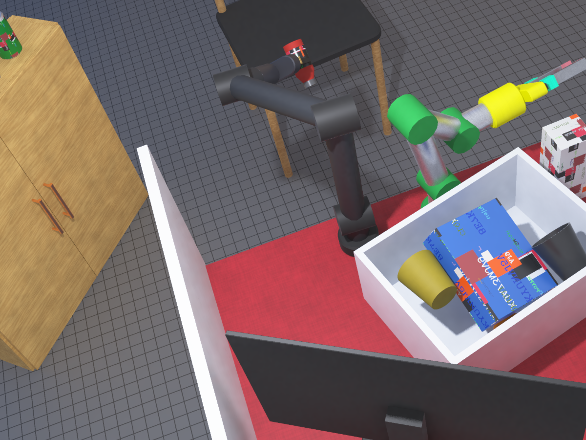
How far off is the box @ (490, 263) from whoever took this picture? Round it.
approximately 1.5 m
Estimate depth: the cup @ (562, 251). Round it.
approximately 1.48 m
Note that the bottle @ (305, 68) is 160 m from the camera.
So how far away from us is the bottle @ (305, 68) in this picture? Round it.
It looks closer to 1.87 m, so I'd double-check that 160 m.
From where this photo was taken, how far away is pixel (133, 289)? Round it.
approximately 2.67 m
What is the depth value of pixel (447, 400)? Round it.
approximately 1.17 m
